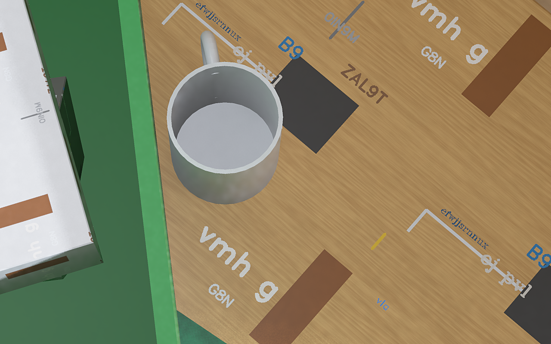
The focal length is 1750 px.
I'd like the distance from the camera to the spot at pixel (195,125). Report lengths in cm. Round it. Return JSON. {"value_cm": 132}
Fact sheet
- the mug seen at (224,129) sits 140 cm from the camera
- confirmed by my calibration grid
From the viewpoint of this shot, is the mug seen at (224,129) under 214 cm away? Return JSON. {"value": true}
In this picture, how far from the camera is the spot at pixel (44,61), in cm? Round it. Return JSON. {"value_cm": 125}
